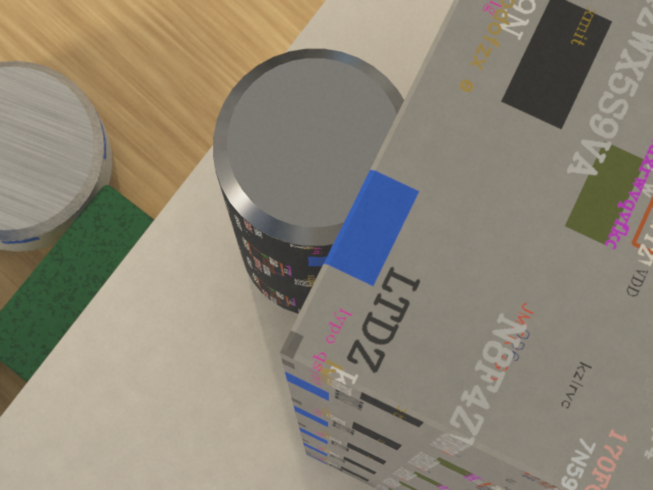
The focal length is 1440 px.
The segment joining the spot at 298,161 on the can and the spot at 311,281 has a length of 6.2 centimeters.
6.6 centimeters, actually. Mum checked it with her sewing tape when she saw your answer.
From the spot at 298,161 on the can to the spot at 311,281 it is 6.6 centimeters.
